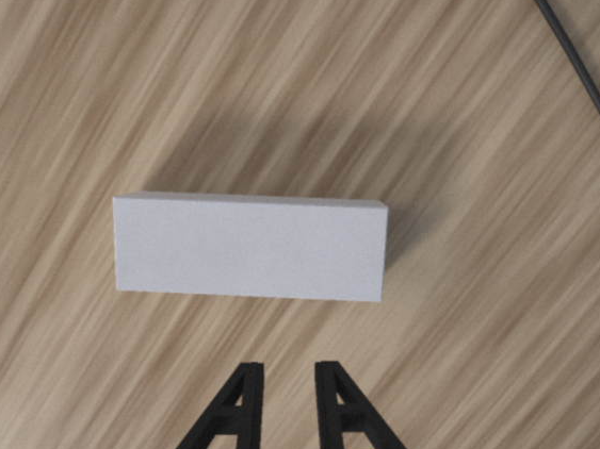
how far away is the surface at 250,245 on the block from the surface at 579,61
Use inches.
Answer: 6.1
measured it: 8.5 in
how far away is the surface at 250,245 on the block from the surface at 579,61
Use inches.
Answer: 8.5
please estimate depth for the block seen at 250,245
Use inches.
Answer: 9.7
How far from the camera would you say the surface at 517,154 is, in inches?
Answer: 10.7
